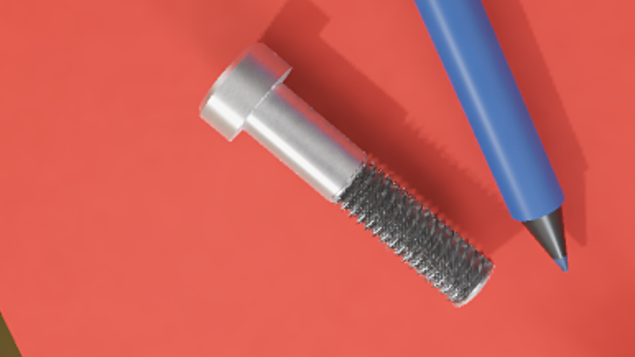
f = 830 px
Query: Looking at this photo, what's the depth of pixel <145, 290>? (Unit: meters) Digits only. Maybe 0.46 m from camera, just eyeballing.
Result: 0.274
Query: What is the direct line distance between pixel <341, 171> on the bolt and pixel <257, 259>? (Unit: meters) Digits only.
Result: 0.058
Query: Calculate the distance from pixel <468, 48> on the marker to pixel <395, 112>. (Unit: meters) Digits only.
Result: 0.034
